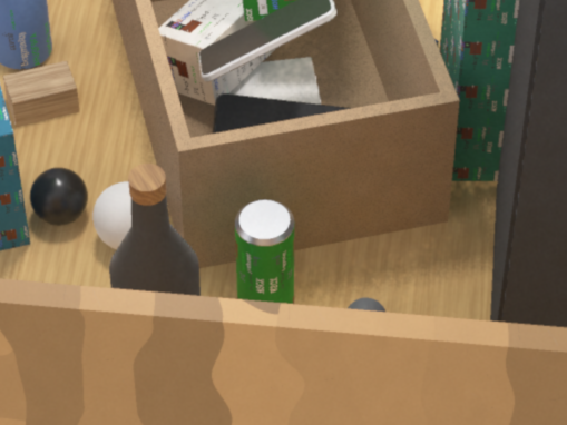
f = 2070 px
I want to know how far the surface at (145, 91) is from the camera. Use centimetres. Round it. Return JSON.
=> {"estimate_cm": 204}
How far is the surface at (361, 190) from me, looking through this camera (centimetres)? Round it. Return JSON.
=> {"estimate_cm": 195}
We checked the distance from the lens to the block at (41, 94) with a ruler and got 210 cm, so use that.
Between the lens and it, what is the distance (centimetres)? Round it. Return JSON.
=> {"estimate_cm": 210}
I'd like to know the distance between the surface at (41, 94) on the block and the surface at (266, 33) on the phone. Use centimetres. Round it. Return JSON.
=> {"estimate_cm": 26}
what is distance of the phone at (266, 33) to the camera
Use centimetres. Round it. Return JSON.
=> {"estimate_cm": 199}
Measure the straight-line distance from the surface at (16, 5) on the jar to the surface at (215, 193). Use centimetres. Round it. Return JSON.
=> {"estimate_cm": 33}
